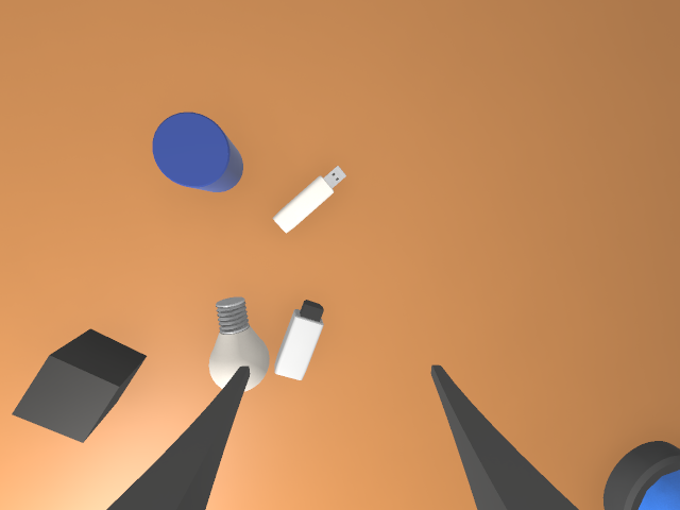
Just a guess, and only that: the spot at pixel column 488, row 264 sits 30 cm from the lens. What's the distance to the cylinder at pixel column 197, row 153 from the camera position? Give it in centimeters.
14 cm
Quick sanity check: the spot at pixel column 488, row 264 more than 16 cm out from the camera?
yes
